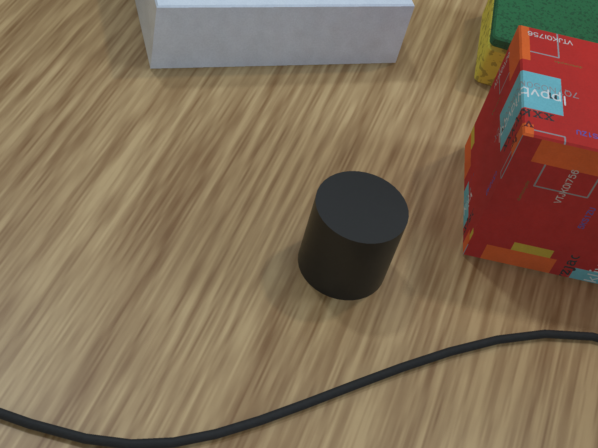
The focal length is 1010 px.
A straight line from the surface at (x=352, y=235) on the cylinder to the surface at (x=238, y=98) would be 11.9 cm long.
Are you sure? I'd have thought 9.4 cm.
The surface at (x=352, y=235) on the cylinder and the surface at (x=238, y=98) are 11.9 cm apart.
